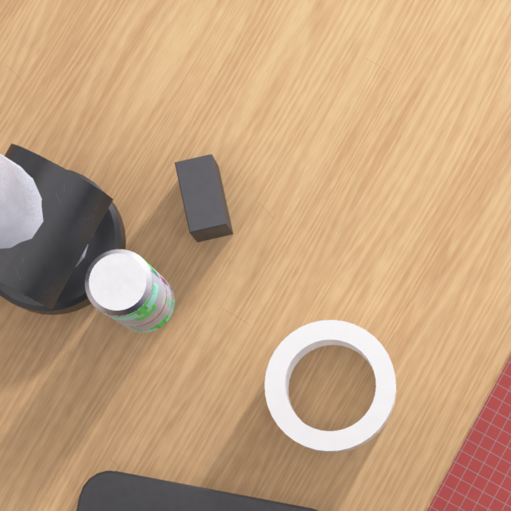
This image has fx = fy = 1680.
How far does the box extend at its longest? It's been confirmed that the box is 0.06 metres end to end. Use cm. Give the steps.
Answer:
Physical size = 6.0 cm, as given
No estimate is needed, so the answer is 6.0 cm.
